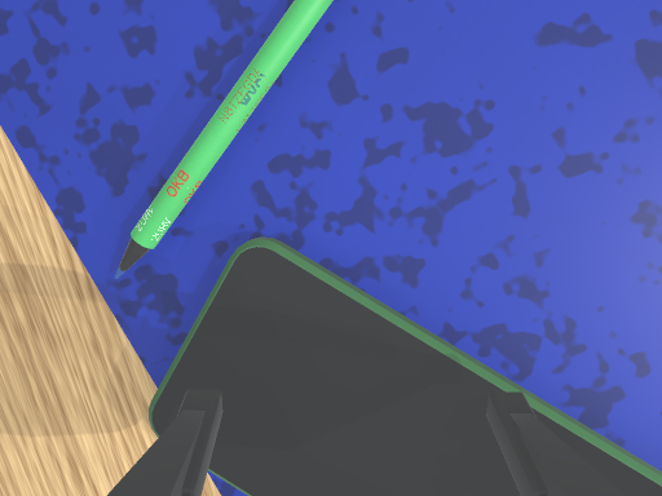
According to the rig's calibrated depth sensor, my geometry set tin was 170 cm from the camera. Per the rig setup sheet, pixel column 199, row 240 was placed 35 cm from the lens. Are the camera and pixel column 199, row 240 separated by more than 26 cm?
Yes.
